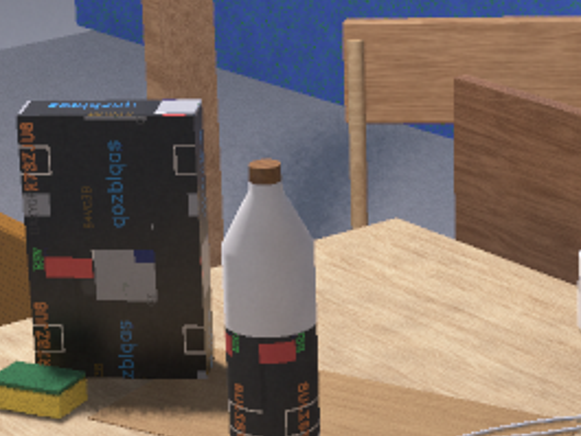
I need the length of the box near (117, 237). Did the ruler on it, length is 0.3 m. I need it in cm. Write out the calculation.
Real size: about 30.0 cm (given)
There's nothing to calculate: the length is 30.0 cm.
